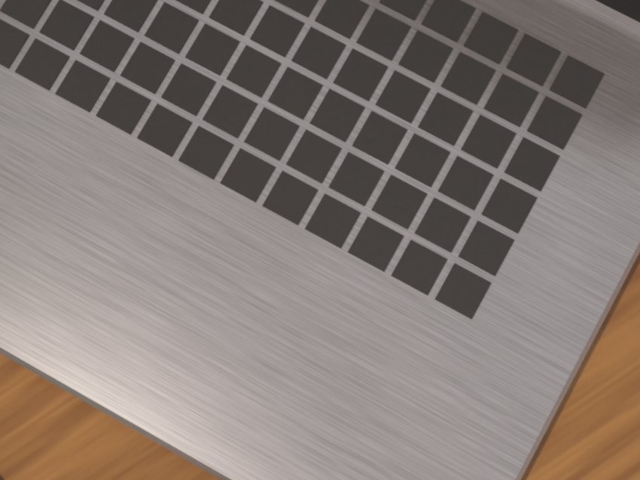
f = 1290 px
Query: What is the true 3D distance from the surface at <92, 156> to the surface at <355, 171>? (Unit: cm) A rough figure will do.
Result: 10 cm
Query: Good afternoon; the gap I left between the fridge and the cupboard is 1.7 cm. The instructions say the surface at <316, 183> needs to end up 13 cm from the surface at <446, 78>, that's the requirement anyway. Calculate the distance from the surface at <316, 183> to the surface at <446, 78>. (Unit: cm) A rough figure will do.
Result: 7 cm
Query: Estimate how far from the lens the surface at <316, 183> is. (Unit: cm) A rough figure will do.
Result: 51 cm
